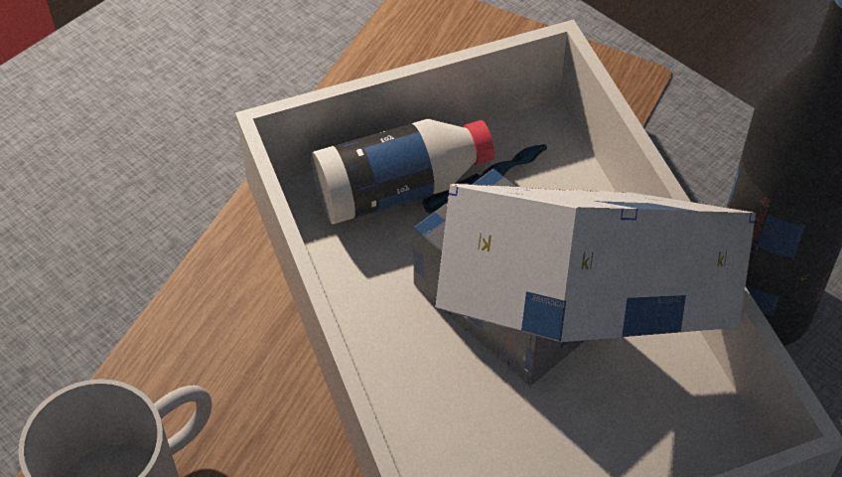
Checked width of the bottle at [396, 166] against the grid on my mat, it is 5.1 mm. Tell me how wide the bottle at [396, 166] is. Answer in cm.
I think there's been a mix-up: it looks like 5.1 cm, not 5.1 mm.
